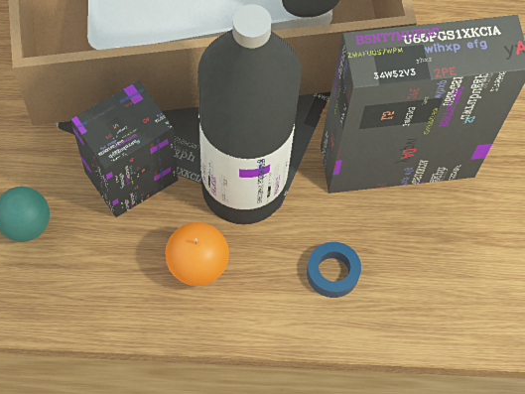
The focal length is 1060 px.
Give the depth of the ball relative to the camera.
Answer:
Approximately 1.052 meters.
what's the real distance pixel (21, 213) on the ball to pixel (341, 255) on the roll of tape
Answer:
Approximately 0.323 meters.
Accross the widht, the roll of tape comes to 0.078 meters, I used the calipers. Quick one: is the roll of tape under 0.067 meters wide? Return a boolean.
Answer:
False
